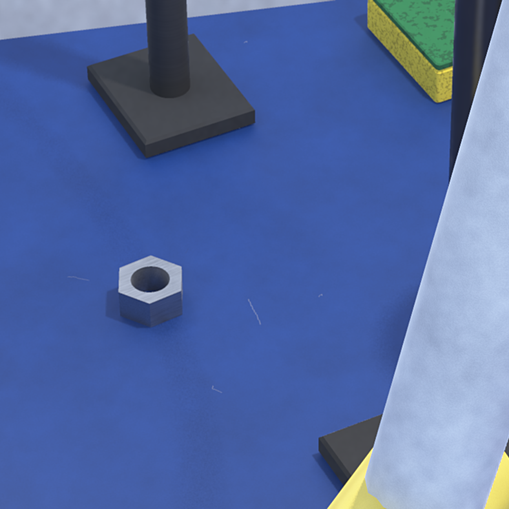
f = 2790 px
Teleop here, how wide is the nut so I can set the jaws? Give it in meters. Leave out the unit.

0.04

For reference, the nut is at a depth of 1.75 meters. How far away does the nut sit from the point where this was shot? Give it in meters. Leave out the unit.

1.75

